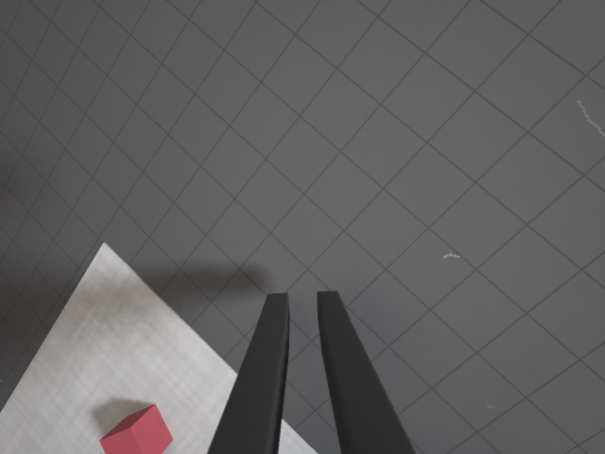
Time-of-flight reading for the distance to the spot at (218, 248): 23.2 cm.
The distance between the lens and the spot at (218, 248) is 23.2 cm.
